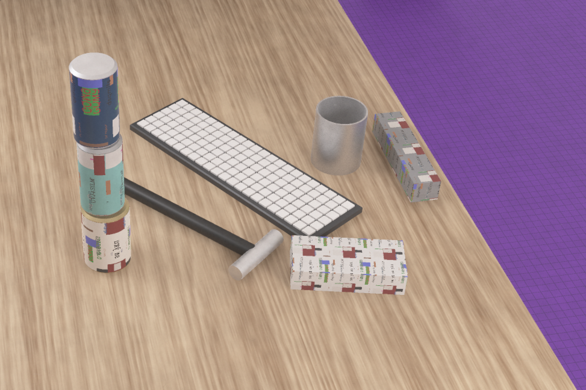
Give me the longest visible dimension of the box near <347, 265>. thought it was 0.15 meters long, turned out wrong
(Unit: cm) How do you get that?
Depth: about 162.3 cm
Opposite edges: (290, 262), (406, 267)
Span in pixels = sqrt((406 - 290)^2 + (267 - 262)^2) = 116 px
Focal length: about 1080 px
Physical span = depth * span in pixels / focal length = 162.3 * 116 / 1080 = 17.4 cm
